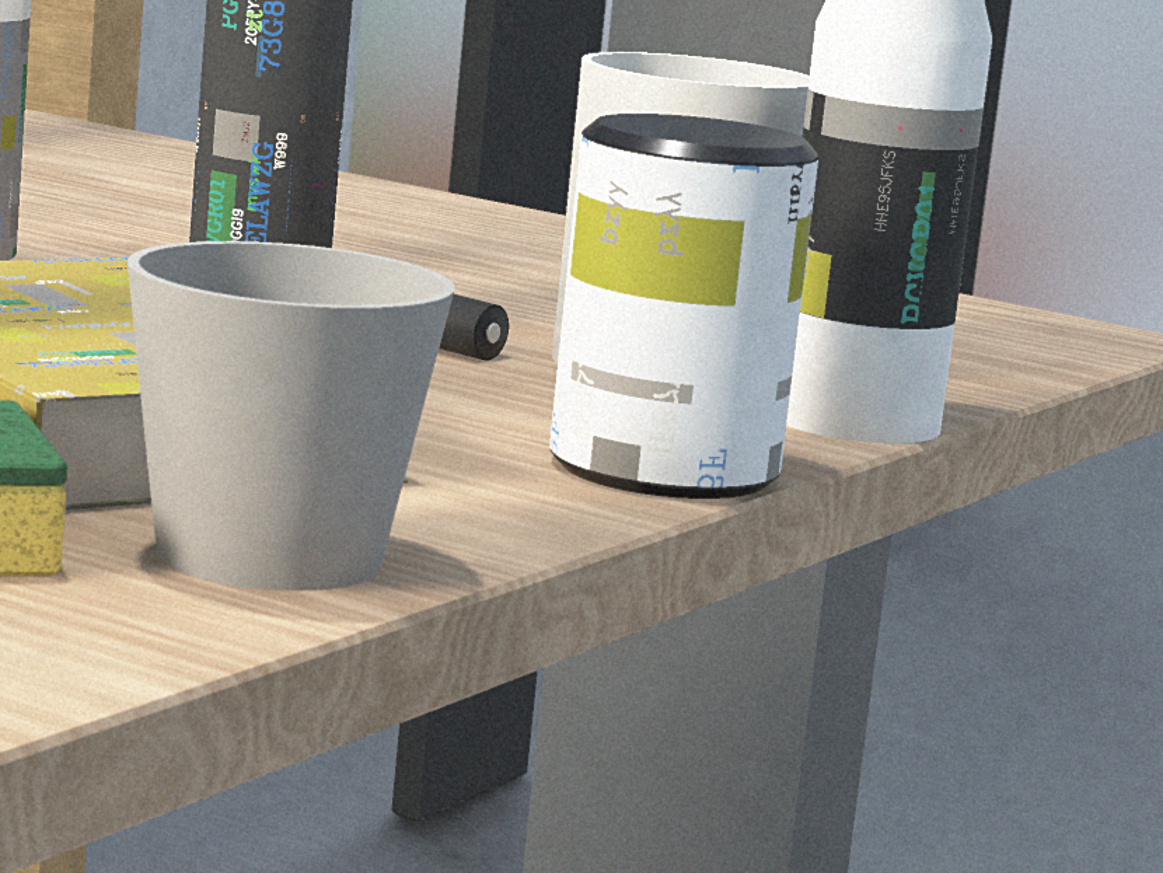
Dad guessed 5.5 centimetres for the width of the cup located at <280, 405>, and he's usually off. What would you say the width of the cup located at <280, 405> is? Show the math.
Depth ~ 82.1 cm
Edge pixels: (142, 408), (418, 425)
Size in the image = sqrt((418 - 142)**2 + (425 - 408)**2) = 277 px
Focal length ~ 3090 px
Actual size = depth * size in the image / focal length = 82.1 * 277 / 3090 = 7.4 cm
